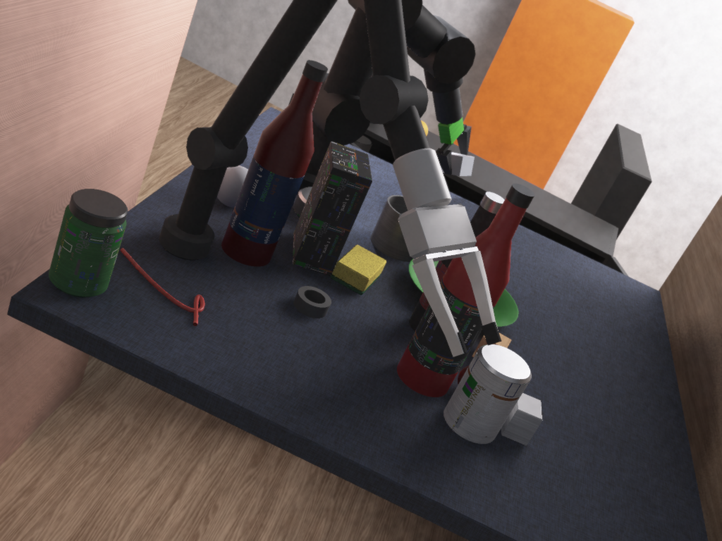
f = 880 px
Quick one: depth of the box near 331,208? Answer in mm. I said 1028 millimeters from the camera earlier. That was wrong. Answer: around 1272 millimeters
